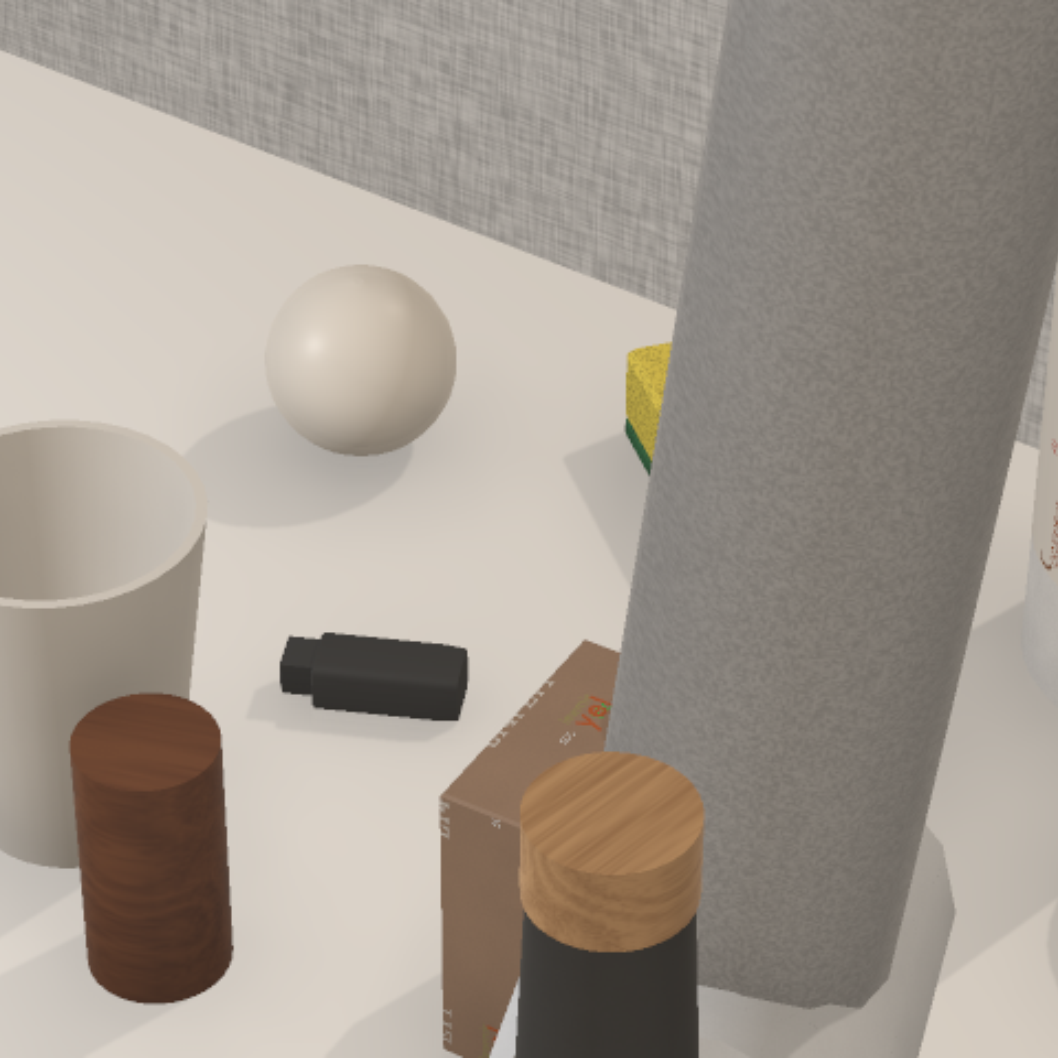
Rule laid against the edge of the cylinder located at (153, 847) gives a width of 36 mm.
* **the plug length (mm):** 52
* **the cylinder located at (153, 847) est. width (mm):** 36
